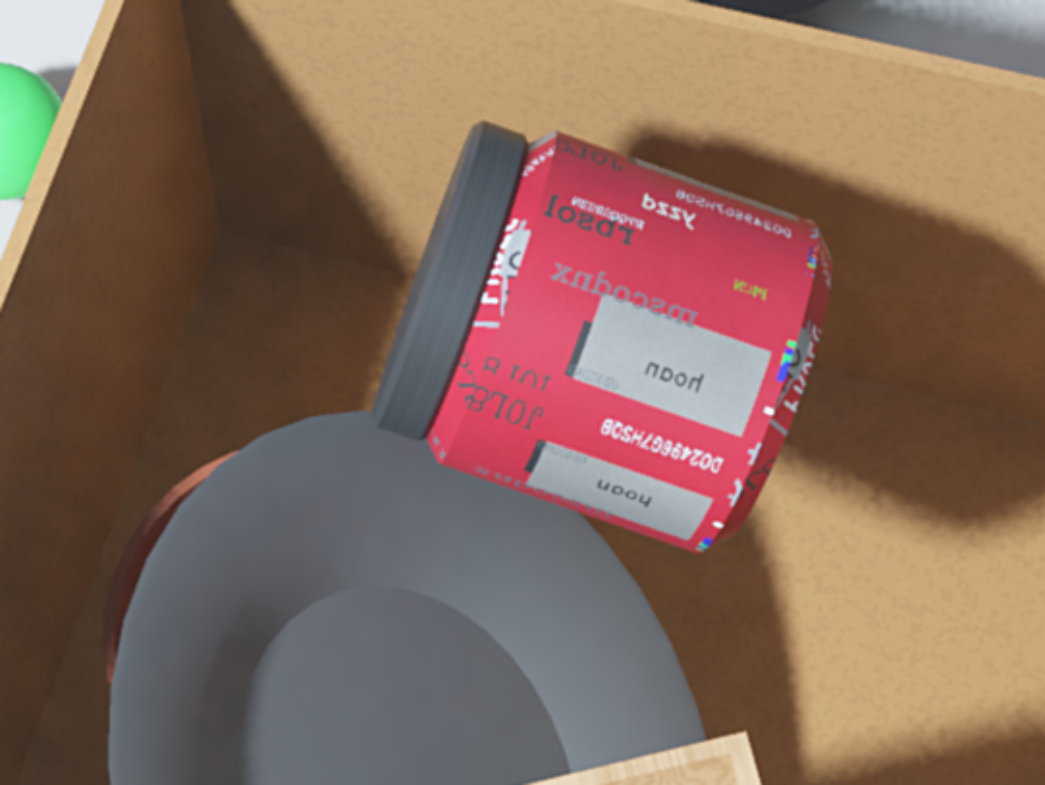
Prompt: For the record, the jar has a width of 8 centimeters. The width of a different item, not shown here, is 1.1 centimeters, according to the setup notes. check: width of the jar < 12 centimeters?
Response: yes

